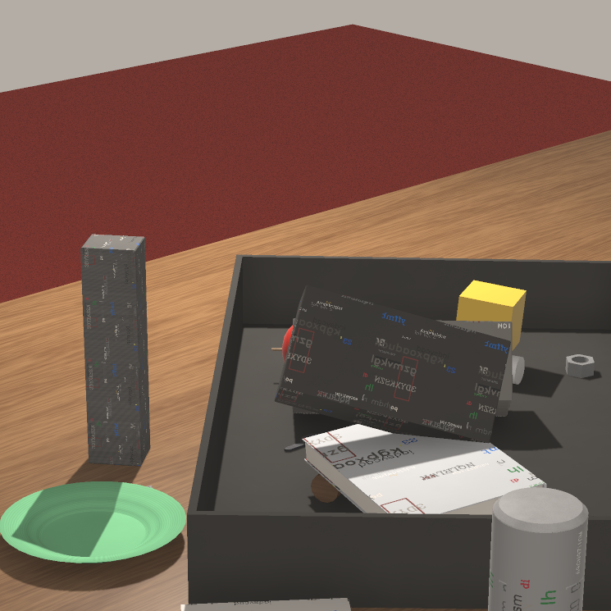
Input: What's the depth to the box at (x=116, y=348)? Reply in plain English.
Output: The distance from the camera to the box at (x=116, y=348) is 1.66m.
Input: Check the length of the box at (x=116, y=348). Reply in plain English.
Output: The longest visible dimension of the box at (x=116, y=348) is 0.2m.
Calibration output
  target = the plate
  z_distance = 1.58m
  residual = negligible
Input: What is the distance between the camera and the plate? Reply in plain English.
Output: The distance between the lens and the plate is 1.58m.
